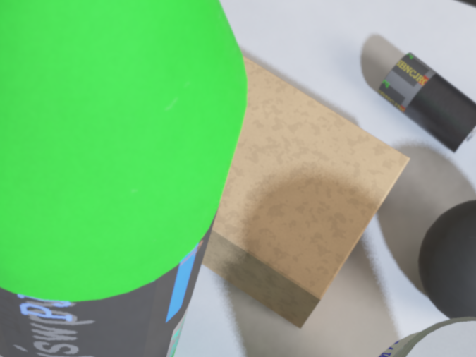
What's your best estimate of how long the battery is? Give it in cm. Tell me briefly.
The span of the battery along its longest direction is 5.2 cm.
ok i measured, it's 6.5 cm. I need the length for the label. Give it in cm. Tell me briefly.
The overall length of the battery works out to 6.5 cm.
